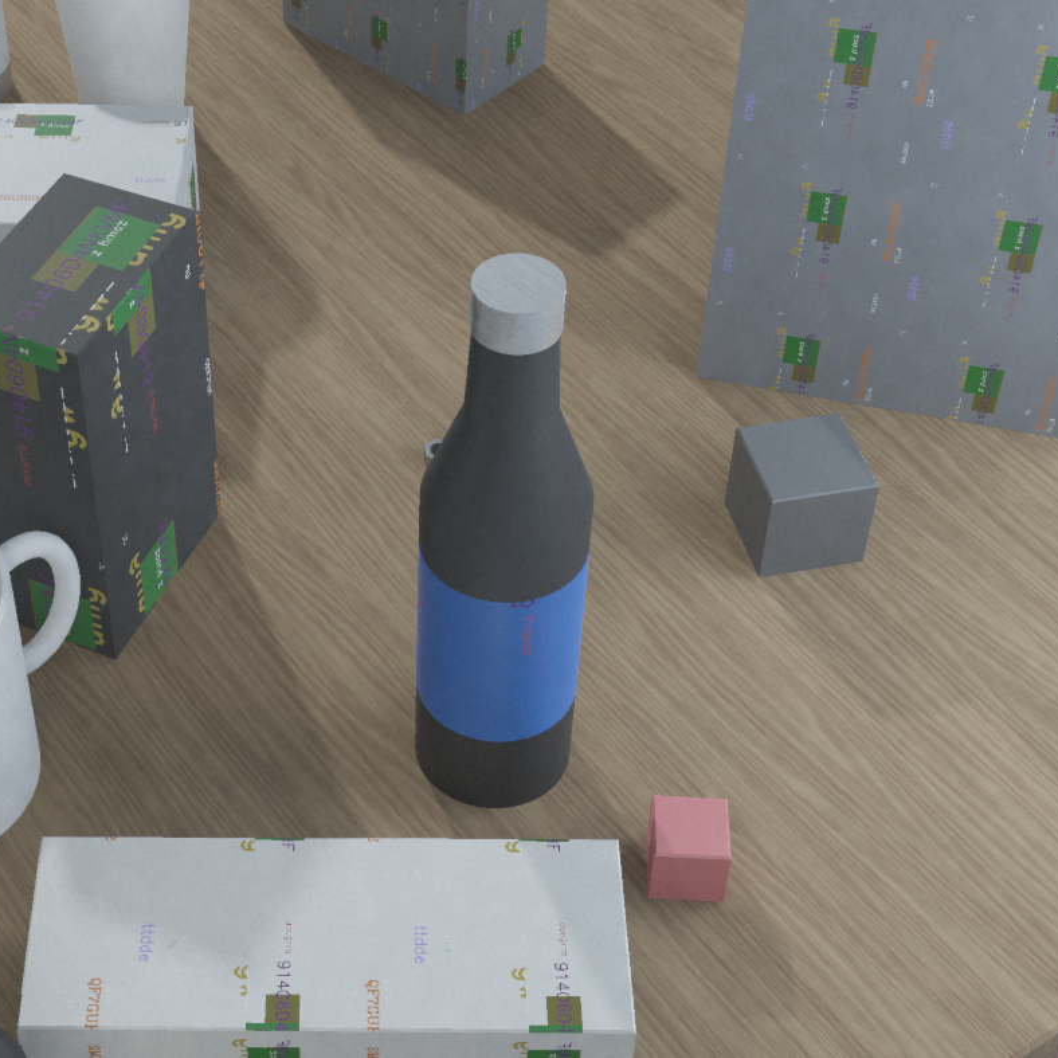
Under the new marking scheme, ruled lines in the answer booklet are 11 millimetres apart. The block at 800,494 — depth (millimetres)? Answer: 899 millimetres
